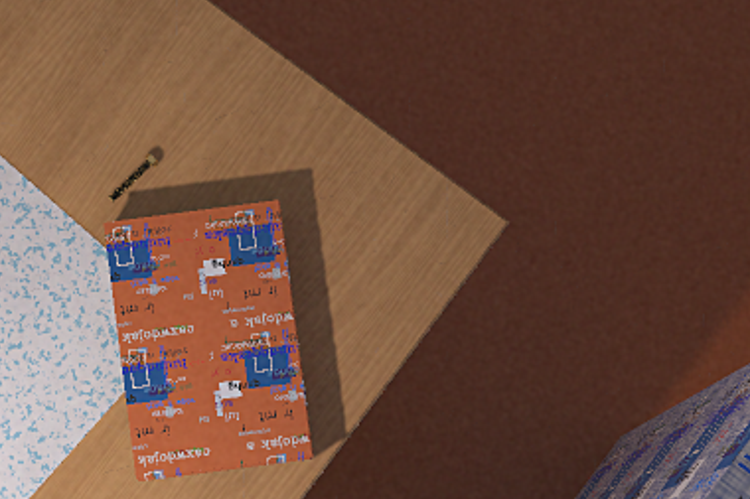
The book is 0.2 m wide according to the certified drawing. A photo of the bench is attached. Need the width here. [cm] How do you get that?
Actual size = 20.0 cm (your figure)
There's nothing to calculate: the width is 20.0 cm.
